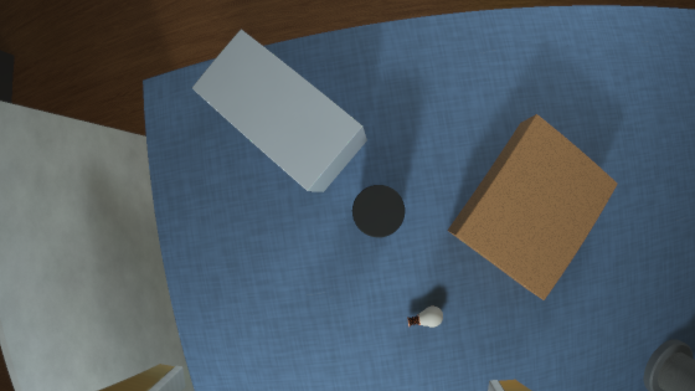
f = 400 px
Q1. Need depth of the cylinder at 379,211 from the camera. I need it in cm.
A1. 38.6 cm

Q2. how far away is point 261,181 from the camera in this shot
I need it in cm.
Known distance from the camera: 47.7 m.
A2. That 47.7 m doesn't fit this picture. I'd estimate 47.7 cm.

